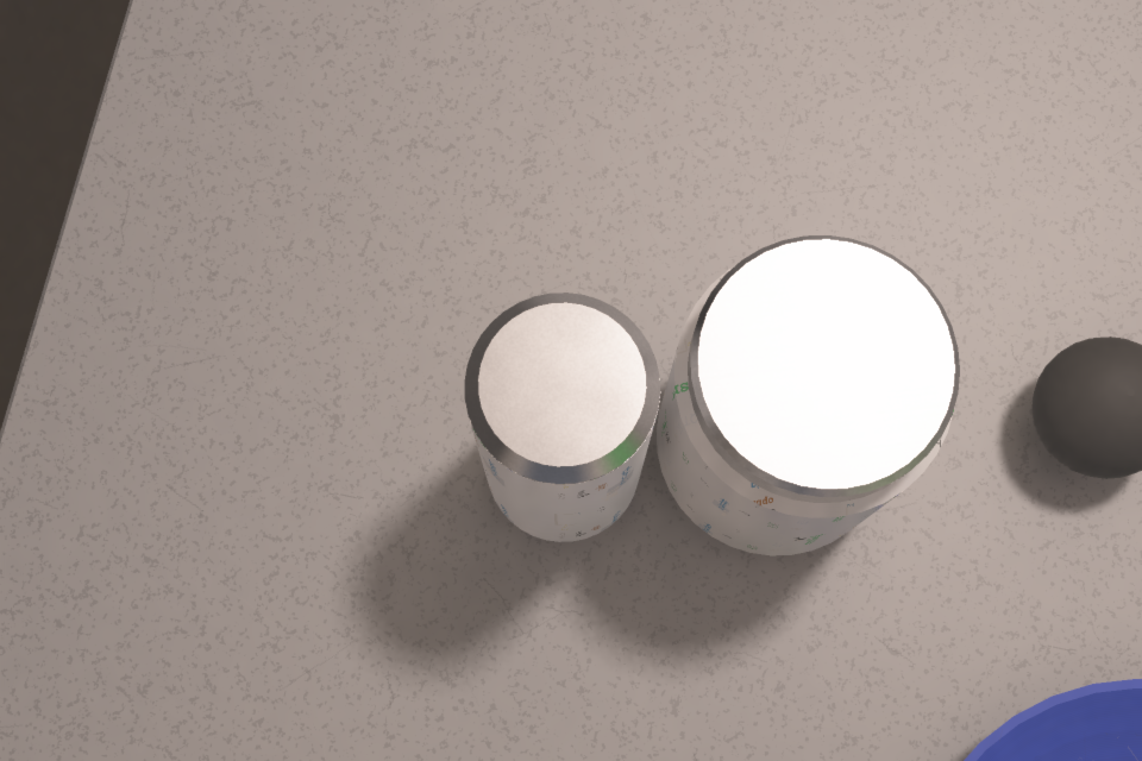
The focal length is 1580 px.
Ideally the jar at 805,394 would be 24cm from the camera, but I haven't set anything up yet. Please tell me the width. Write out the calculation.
Depth ≈ 44.5 cm
Edge pixels: (673, 359), (945, 436)
Size in the image = √((945 - 673)² + (436 - 359)²) = 283 px
Actual size = depth · size in the image / focal length = 44.5 · 283 / 1580 = 8.0 cm
